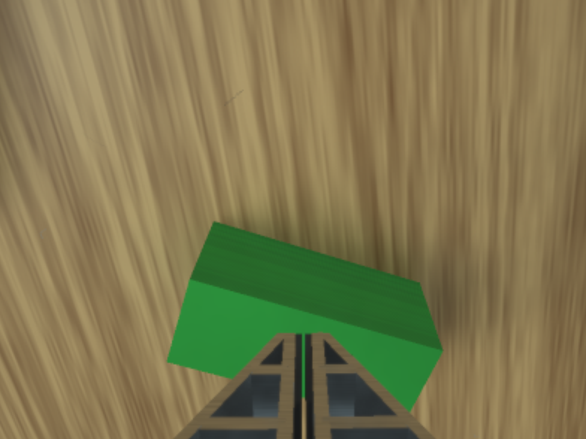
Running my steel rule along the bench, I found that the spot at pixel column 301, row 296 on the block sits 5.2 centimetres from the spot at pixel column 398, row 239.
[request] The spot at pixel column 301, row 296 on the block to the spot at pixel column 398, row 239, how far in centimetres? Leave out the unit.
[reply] 5.2
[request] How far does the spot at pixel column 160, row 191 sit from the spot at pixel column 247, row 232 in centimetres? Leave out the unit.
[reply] 3.6
